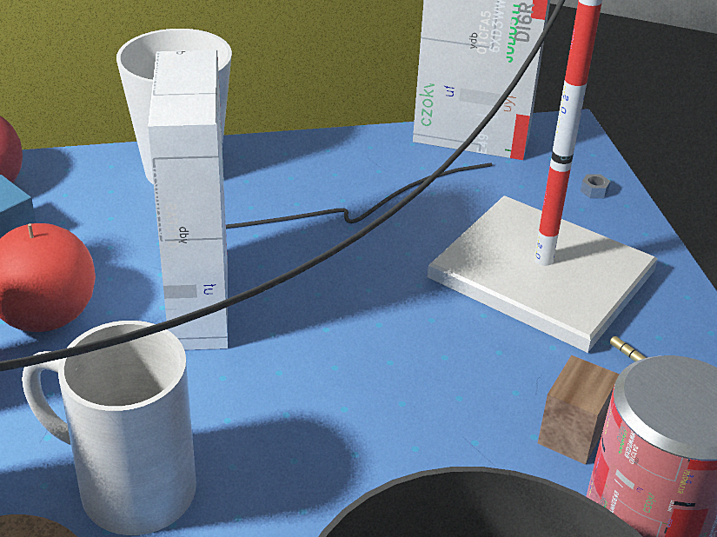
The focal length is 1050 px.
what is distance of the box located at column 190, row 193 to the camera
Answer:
Maybe 624mm.
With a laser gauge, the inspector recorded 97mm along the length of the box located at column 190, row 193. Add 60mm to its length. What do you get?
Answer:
It works out to 157mm.
